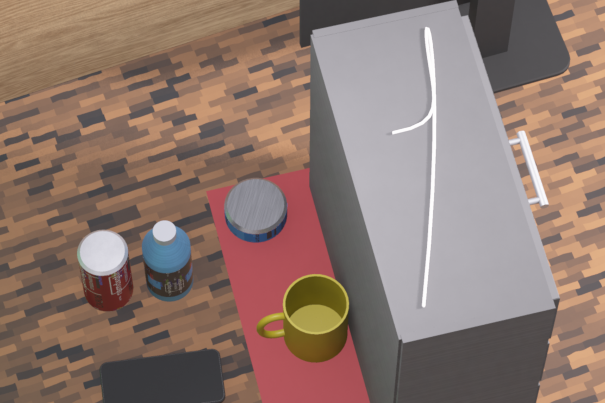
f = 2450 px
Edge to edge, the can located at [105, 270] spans 0.07 m.
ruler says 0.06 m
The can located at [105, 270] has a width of 0.06 m.
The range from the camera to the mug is 3 m.
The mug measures 0.09 m across.
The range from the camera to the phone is 2.96 m.
